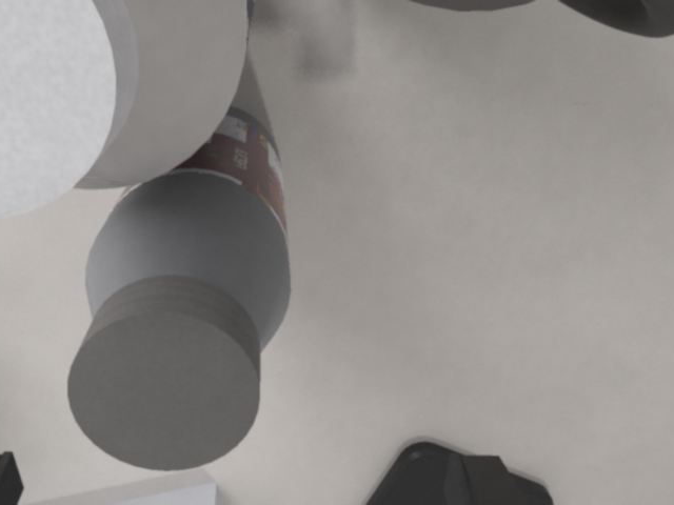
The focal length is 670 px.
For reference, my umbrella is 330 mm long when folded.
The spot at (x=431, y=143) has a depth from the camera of 222 mm.
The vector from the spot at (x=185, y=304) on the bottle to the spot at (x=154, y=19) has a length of 42 mm.
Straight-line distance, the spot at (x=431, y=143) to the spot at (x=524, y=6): 49 mm.
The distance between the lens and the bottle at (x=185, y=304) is 102 mm.
